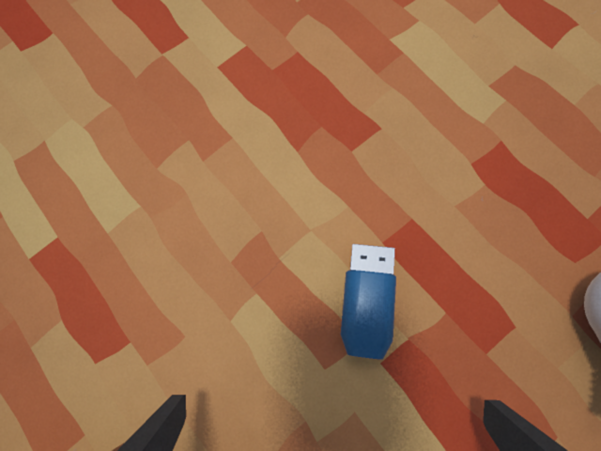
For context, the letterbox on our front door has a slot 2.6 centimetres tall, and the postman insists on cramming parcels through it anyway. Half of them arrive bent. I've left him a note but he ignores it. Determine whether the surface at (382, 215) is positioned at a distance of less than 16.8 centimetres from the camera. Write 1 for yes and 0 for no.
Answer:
1
